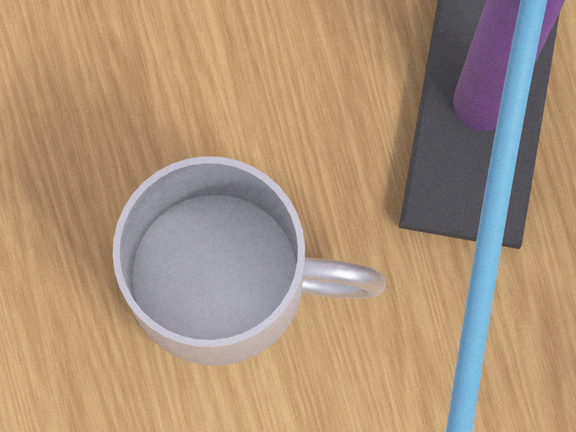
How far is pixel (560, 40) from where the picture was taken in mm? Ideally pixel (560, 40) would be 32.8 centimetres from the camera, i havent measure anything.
1117
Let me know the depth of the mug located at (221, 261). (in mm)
1097
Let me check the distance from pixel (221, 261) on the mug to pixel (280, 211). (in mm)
57
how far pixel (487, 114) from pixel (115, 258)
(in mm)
181
